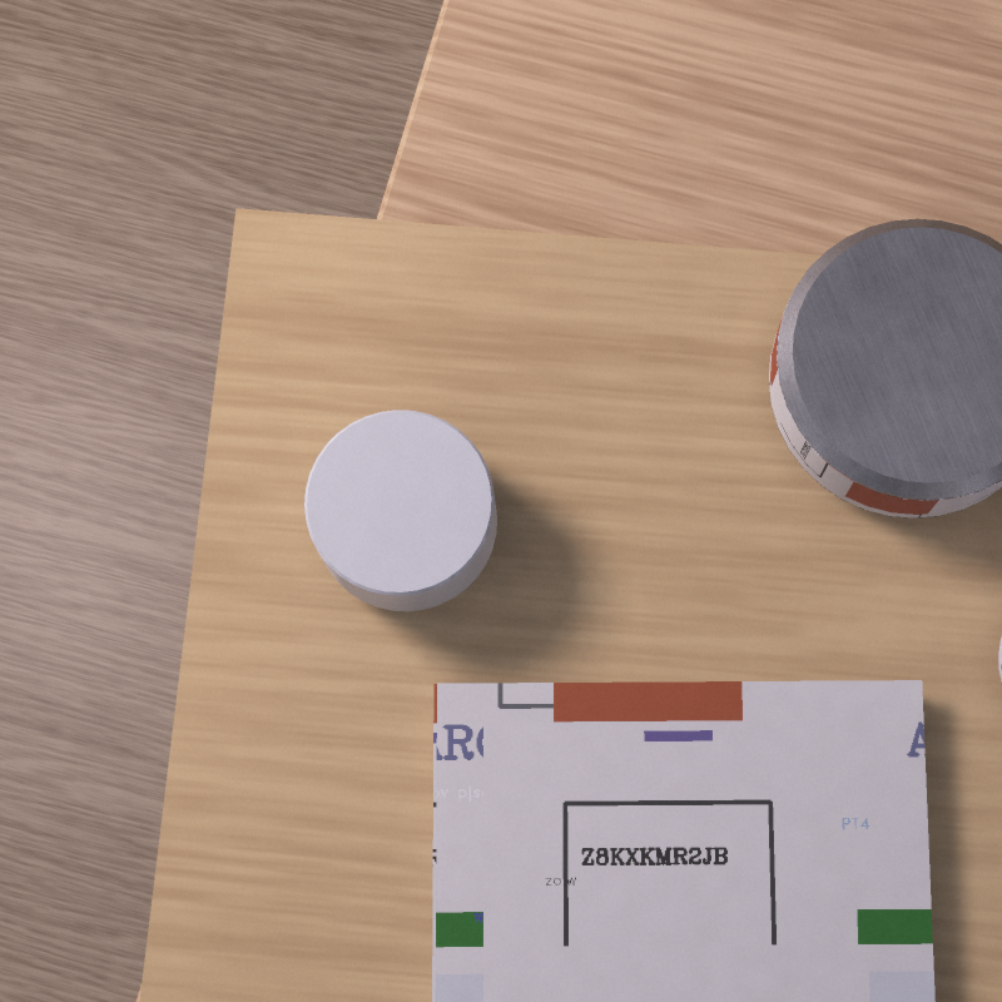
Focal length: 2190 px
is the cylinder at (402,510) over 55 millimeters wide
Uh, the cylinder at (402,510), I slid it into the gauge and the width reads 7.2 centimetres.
Yes.
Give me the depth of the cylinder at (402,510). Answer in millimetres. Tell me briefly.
Depth: 834 millimeters.
